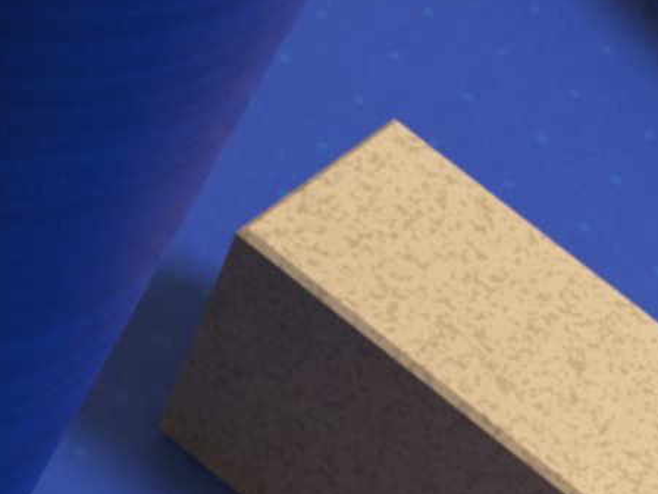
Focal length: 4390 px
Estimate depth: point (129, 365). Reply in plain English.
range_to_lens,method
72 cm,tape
72 cm.
